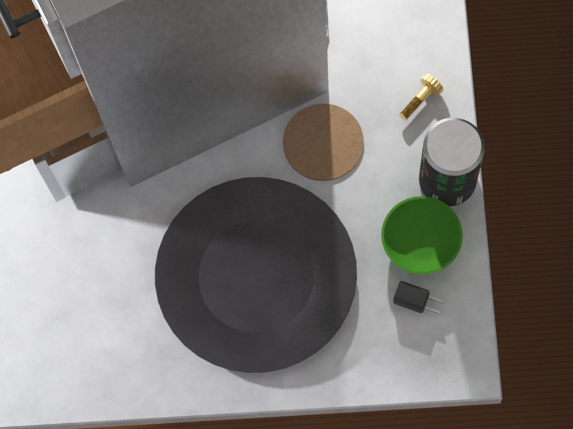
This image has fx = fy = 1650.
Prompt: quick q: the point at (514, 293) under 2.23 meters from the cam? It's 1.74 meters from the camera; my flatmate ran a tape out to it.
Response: Yes

